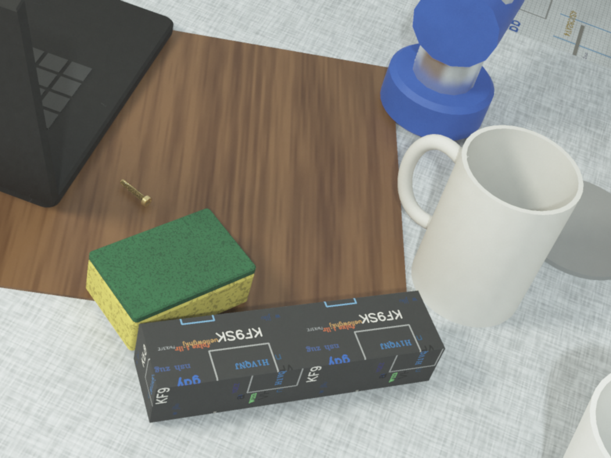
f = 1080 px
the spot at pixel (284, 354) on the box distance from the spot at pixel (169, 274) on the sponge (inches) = 3.4
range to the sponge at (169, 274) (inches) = 25.4
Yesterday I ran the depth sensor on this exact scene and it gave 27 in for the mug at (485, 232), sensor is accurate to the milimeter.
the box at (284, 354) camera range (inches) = 25.6
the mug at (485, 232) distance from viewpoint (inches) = 27
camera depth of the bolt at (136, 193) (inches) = 29.8
